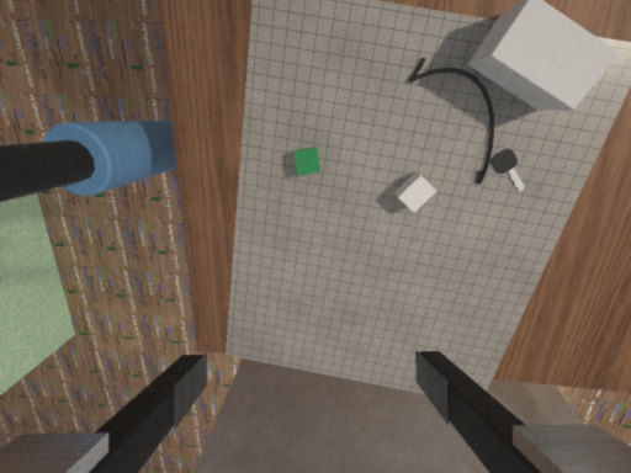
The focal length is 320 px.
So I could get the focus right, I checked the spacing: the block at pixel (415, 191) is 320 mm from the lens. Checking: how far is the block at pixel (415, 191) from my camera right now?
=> 320 mm
